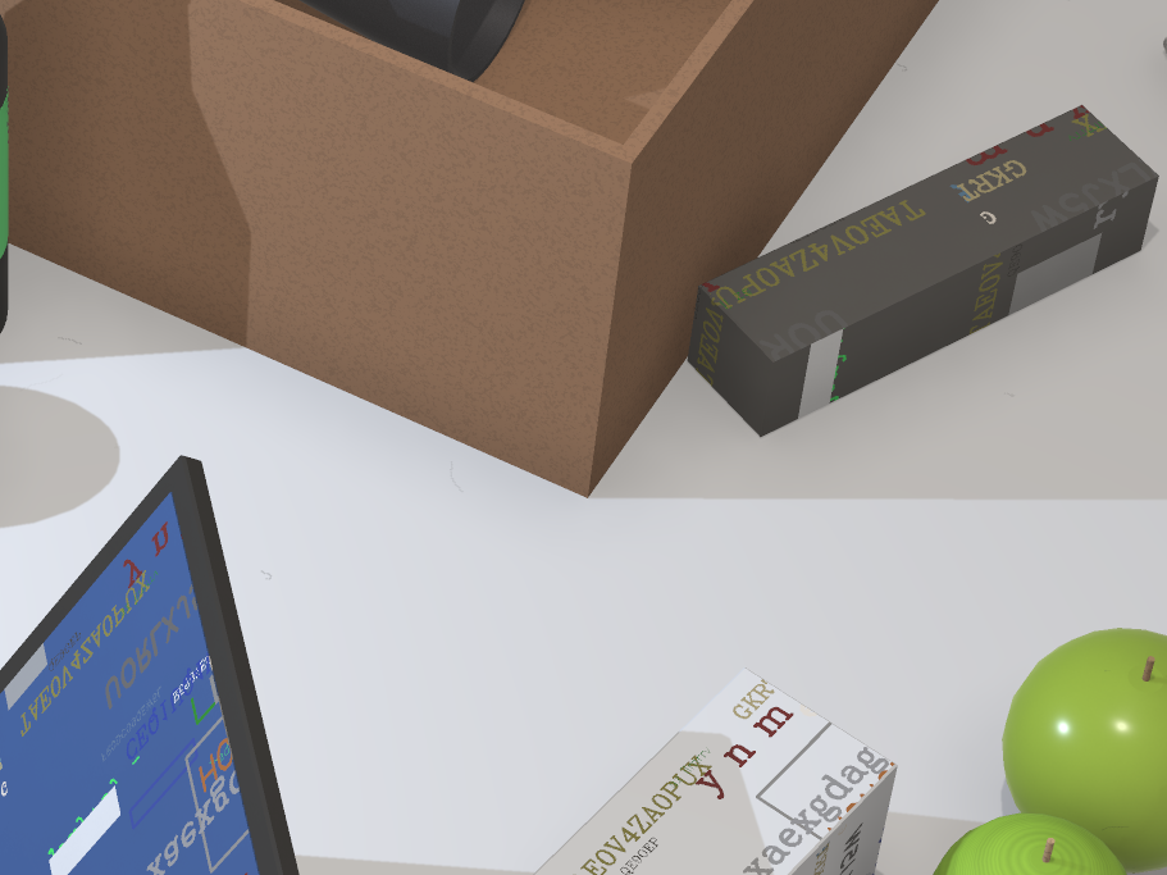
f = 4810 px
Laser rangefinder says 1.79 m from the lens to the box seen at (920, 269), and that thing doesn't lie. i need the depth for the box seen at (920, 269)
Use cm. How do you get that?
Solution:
Depth ~ 179.0 cm (given)
Answer: 179.0 cm
